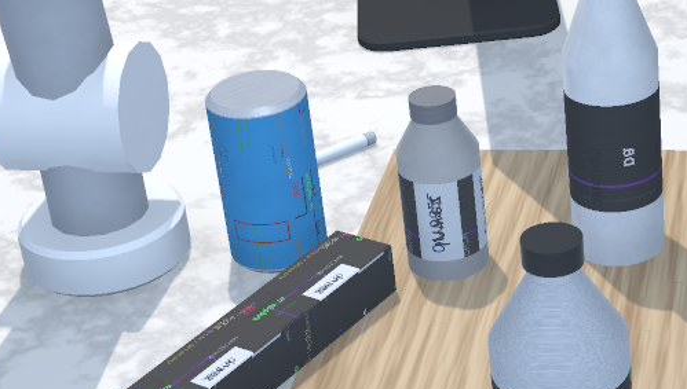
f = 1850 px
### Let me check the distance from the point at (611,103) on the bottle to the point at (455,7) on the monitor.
18 inches.

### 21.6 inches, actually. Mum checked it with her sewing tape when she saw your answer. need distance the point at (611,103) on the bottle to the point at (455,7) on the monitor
21.6 inches.

